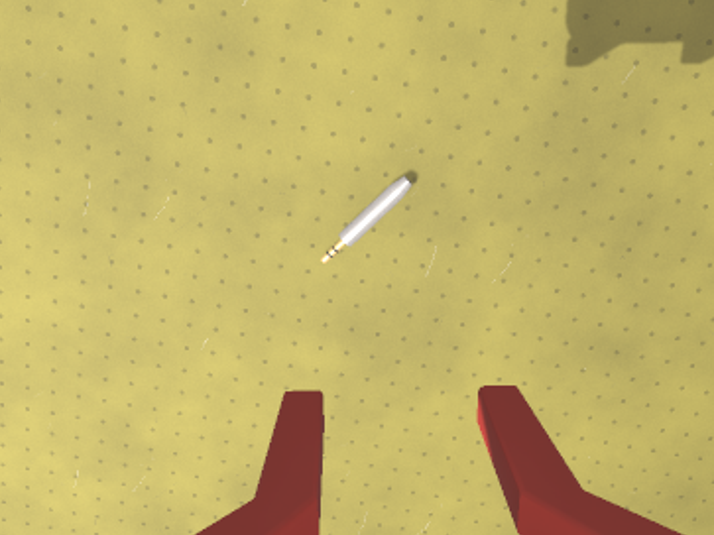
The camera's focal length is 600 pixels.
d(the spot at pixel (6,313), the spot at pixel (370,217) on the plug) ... 7 inches
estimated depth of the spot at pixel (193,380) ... 11.5 inches
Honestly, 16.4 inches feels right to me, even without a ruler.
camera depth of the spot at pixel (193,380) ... 11.5 inches
